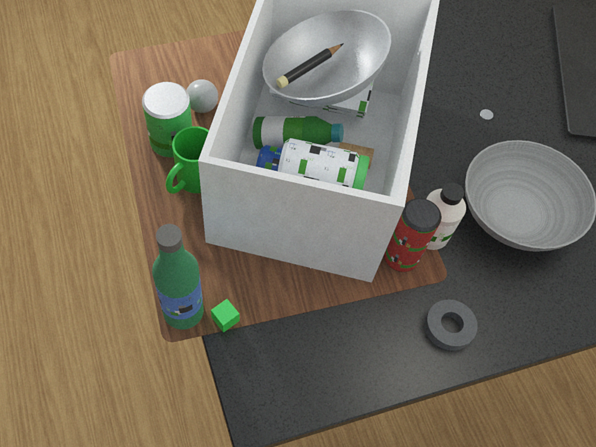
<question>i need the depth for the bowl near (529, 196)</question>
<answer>roughly 104.7 cm</answer>
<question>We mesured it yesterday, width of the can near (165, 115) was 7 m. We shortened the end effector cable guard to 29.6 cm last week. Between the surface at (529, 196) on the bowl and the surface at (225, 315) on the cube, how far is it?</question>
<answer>roughly 53.4 cm</answer>
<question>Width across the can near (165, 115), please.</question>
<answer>That 7 m doesn't fit this picture. I'd estimate 7 cm.</answer>
